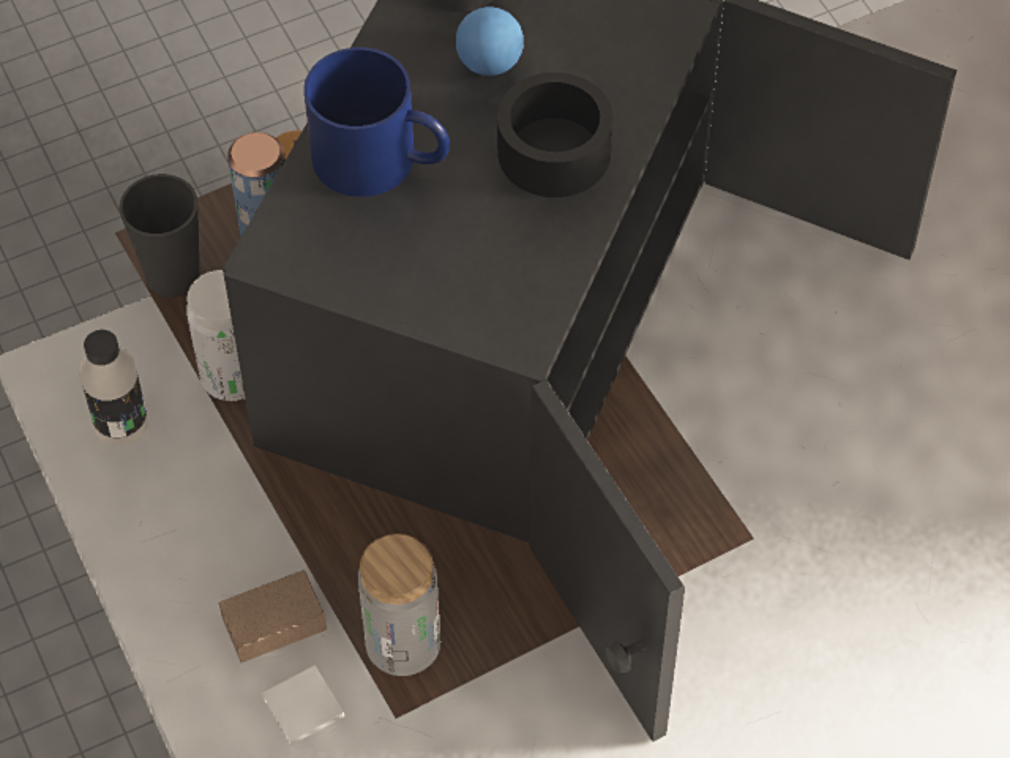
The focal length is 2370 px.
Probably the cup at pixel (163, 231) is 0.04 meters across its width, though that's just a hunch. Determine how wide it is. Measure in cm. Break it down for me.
Distance ≈ 220.5 cm
Endpoints: (130, 236), (198, 235)
Apparent span = sqrt((198 - 130)^2 + (236 - 235)^2) = 68 px
Real span = distance * apparent span / focal length = 220.5 * 68 / 2370 = 6.3 cm
